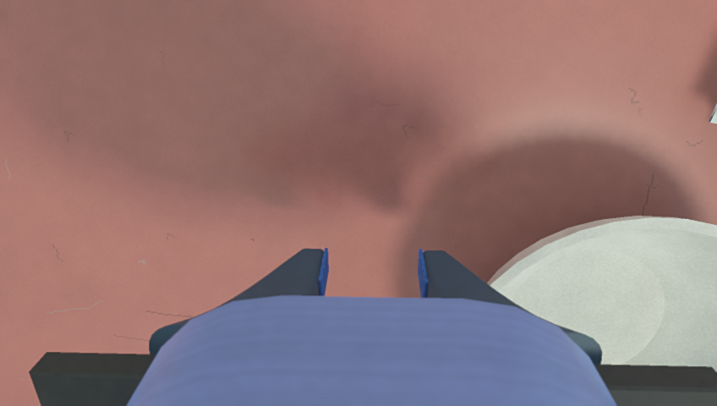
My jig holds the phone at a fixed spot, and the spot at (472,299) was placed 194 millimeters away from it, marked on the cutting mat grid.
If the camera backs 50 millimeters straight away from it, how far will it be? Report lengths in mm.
244
